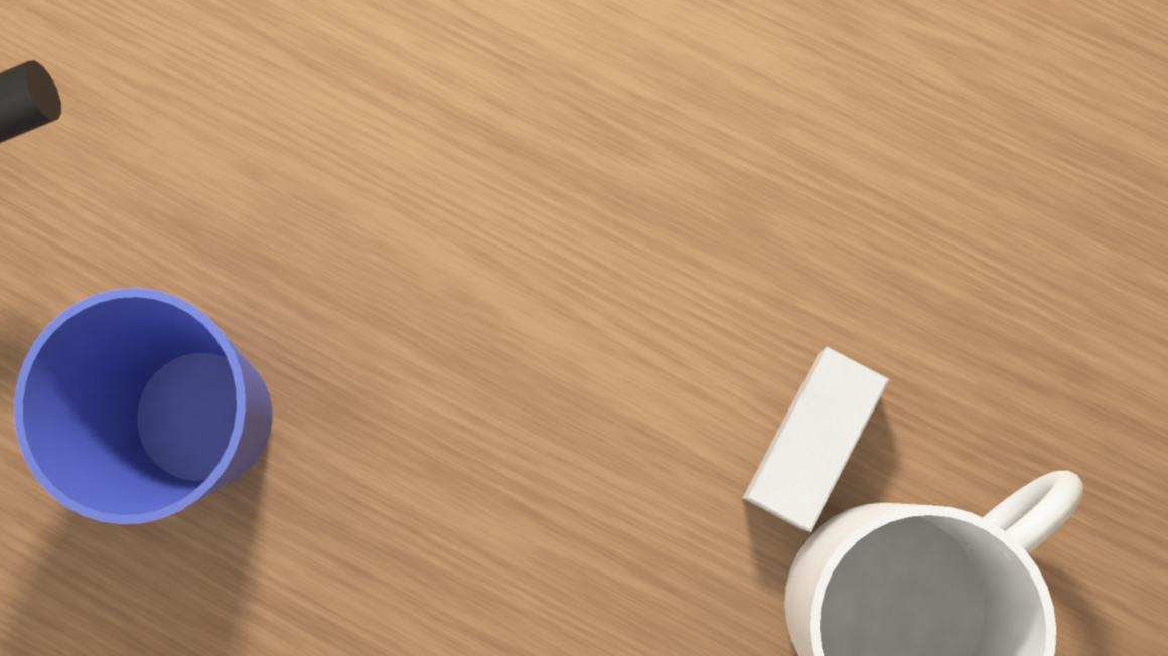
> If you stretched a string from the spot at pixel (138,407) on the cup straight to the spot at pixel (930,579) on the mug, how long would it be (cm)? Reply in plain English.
They're about 31.3 centimeters apart.
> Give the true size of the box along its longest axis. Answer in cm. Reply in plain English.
Looks like 6.3 centimeters.
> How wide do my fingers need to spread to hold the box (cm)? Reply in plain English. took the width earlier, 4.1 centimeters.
4.1 centimeters wide.
